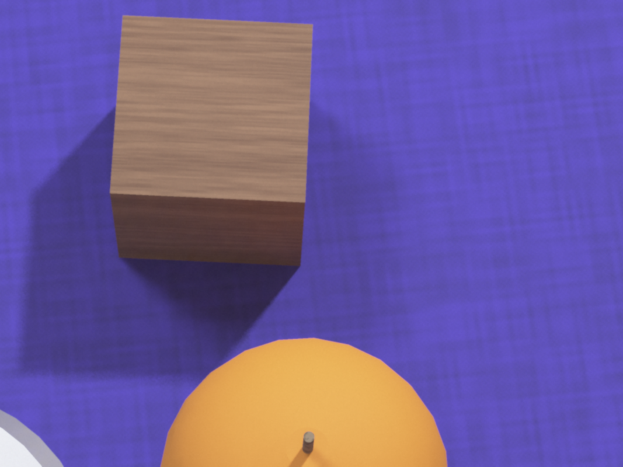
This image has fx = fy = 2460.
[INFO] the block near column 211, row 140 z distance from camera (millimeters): 596
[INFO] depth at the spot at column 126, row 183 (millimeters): 591
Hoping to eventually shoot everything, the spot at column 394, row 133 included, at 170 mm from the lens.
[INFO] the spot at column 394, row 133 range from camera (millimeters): 649
